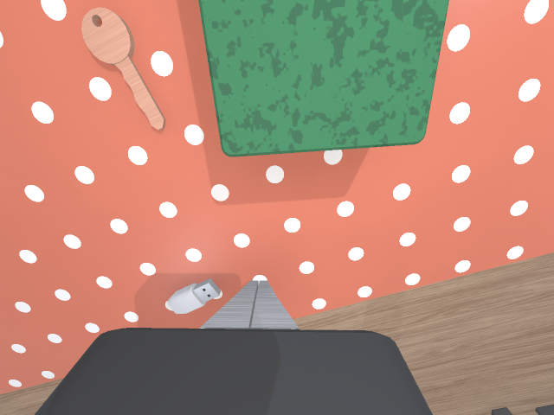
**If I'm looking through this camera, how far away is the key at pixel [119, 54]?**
approx. 9.3 cm

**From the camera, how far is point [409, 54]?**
approx. 6.5 cm

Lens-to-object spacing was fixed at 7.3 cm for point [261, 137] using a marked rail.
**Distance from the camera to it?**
7.3 cm

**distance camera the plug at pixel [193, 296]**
approx. 13.4 cm

